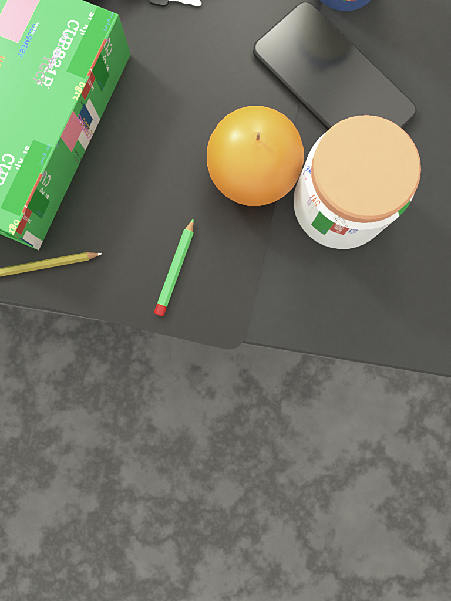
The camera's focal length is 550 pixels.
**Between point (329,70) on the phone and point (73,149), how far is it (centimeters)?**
24.2 cm

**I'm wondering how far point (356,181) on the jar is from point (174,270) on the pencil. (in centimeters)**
17.3 cm

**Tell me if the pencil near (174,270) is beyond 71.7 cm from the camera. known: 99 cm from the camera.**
Yes

